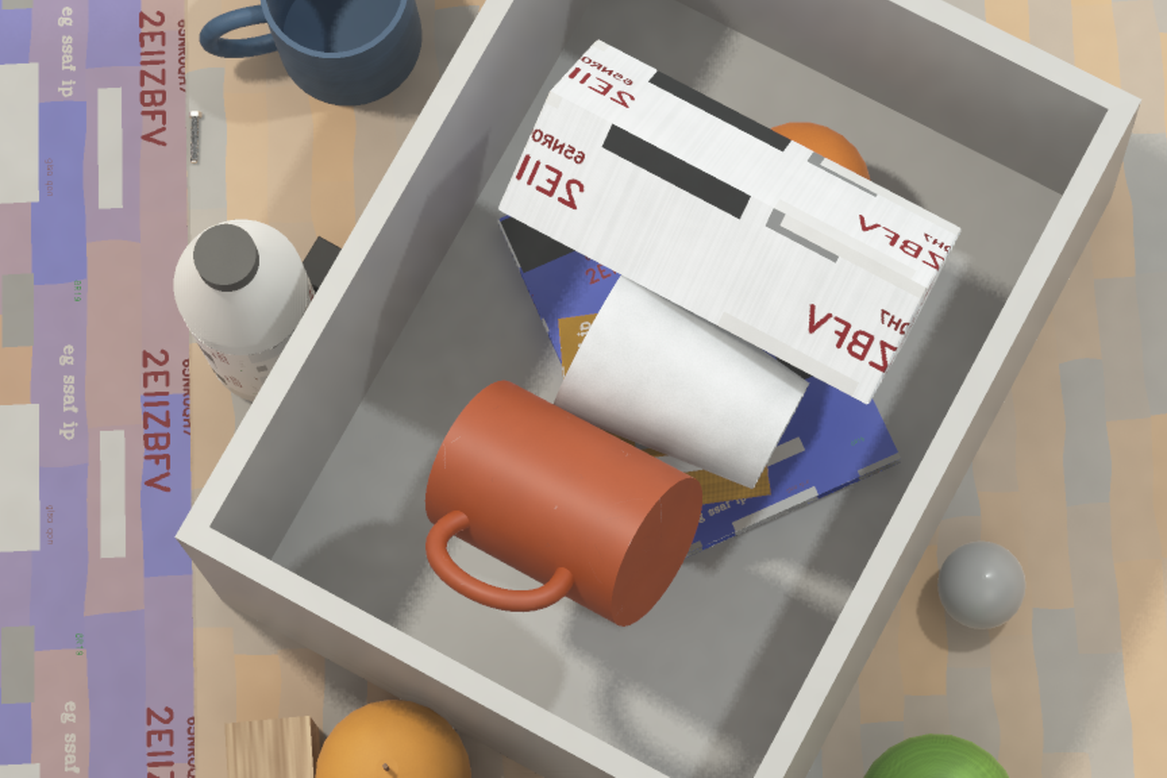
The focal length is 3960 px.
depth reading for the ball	1.94 m
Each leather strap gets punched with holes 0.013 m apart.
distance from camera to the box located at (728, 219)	1.83 m
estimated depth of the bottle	1.89 m
